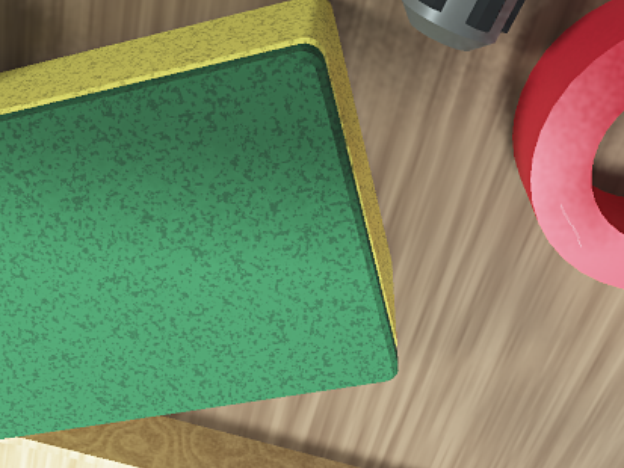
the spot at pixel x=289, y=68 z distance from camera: 10.8 centimetres
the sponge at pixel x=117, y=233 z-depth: 12.4 centimetres
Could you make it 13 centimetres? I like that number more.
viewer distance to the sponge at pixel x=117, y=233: 12.4 centimetres
